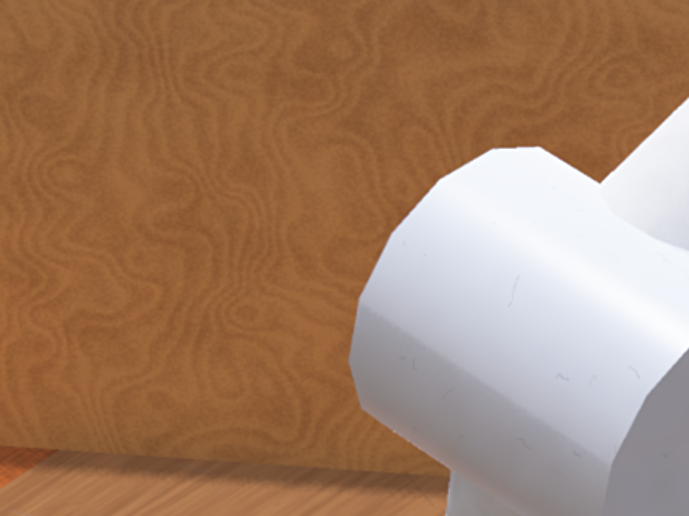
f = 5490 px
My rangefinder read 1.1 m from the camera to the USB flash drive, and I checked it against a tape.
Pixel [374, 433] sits 2.23 m from the camera.
